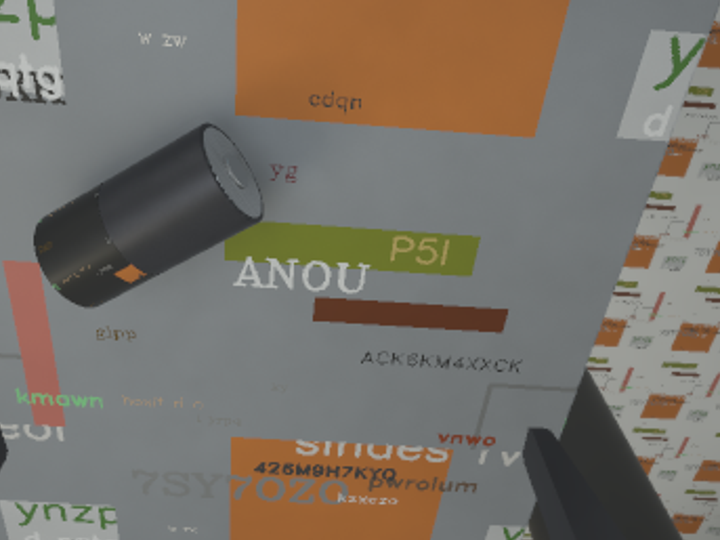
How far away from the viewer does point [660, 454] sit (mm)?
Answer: 1655
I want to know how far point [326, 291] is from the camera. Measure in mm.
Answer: 221
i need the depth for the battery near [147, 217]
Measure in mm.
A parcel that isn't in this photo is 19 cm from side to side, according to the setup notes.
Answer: 165
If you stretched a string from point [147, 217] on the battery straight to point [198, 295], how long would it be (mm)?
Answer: 59
